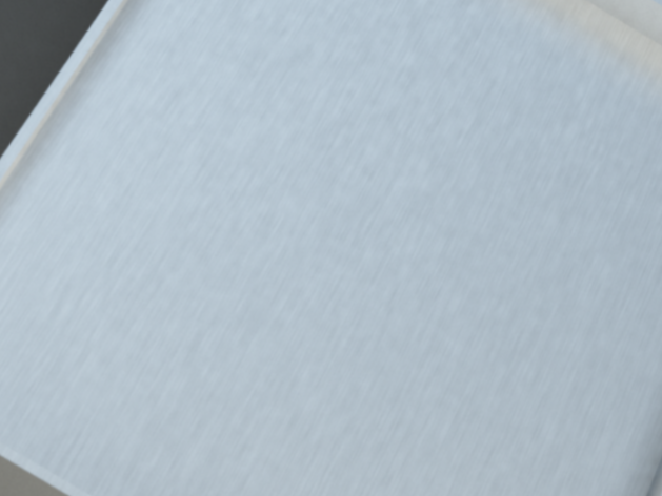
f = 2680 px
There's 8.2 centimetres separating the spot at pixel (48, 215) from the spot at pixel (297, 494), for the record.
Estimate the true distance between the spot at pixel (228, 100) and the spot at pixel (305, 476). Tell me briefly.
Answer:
9.9 centimetres
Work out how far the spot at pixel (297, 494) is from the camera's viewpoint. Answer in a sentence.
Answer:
The depth is 56.8 centimetres.
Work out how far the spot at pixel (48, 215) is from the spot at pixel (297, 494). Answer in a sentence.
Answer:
It comes to 8.2 centimetres.
